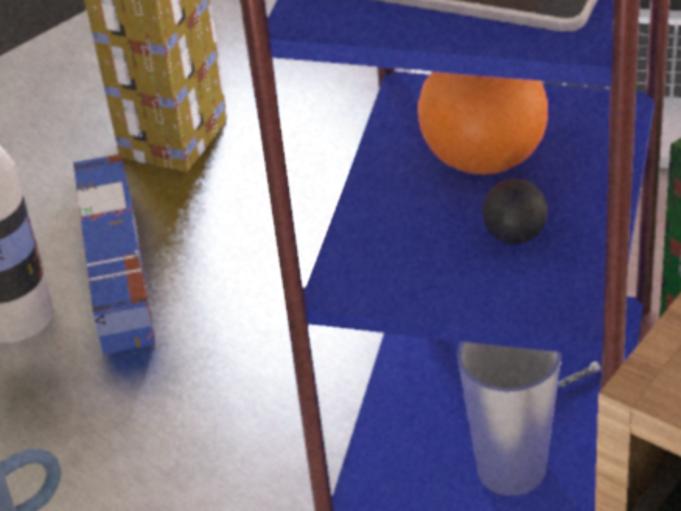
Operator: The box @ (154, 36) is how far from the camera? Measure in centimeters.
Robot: 132.4
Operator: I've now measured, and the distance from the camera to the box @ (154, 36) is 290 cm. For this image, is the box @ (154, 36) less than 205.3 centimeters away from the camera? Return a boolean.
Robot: False
